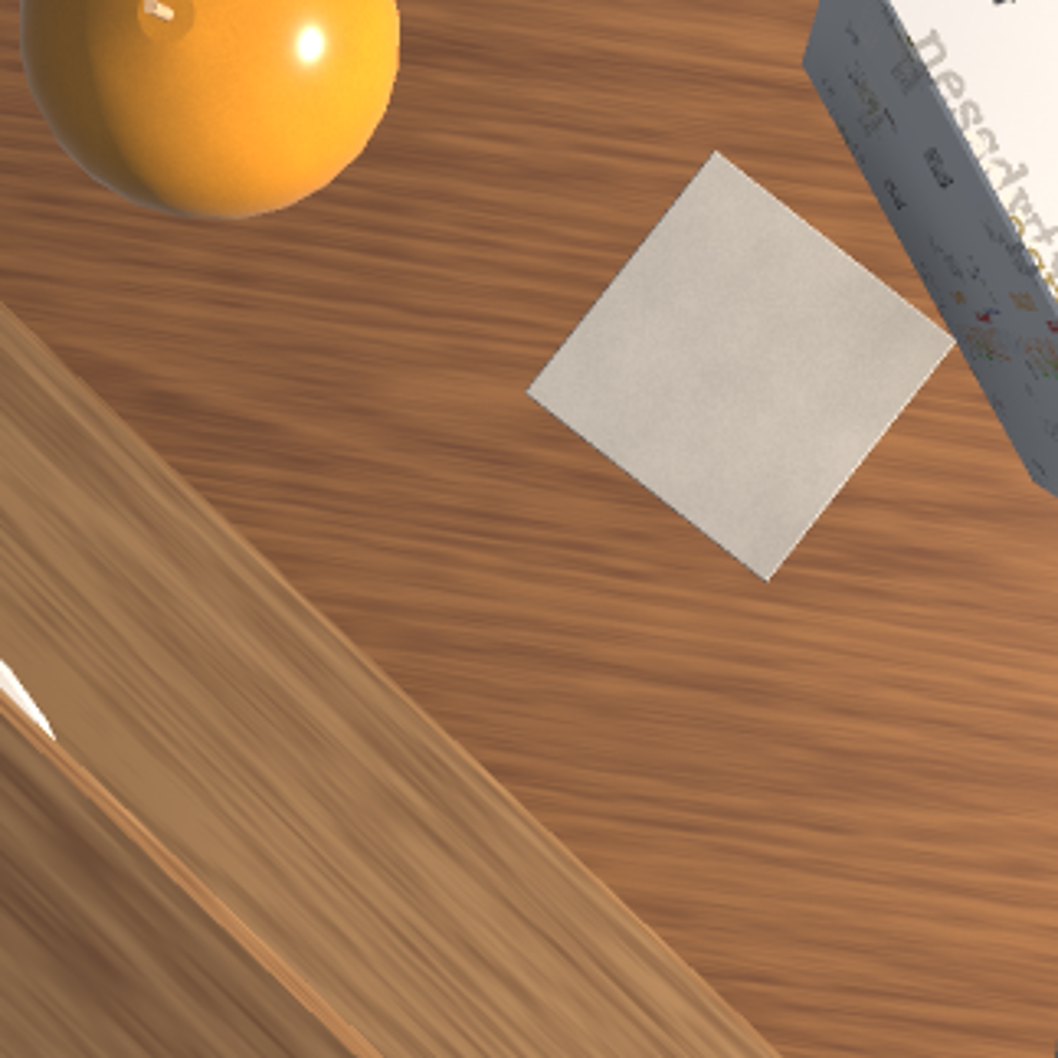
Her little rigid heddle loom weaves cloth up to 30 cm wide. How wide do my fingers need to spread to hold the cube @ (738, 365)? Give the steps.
Depth ≈ 38.5 cm
Endpoints: (619, 271), (861, 461)
Span in the image = √((861 - 619)² + (461 - 271)²) = 308 px
Focal length ≈ 2060 px
Physical span = depth × span in the image / focal length = 38.5 × 308 / 2060 = 5.8 cm
